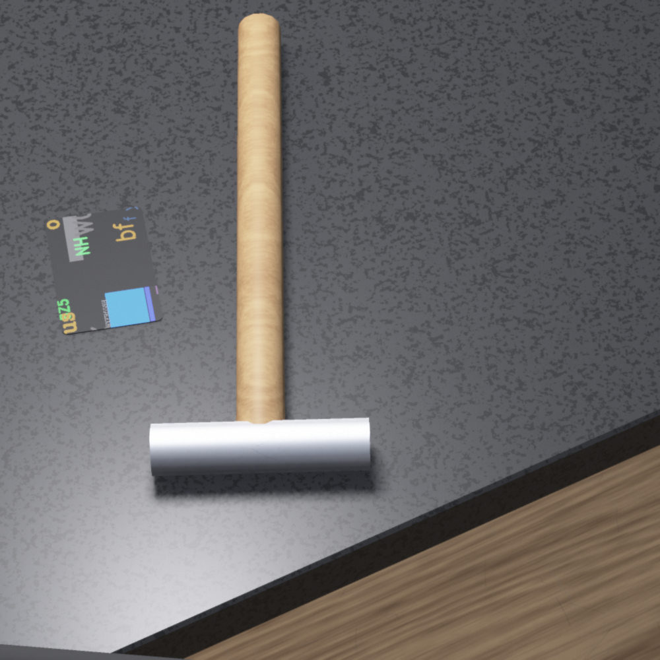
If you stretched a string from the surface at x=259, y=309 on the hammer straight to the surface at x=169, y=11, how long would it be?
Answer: 0.27 m
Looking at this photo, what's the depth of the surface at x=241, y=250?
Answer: 1.47 m
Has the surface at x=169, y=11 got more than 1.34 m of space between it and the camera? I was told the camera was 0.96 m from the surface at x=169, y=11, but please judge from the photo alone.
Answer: yes
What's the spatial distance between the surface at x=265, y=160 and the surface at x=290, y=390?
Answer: 0.15 m
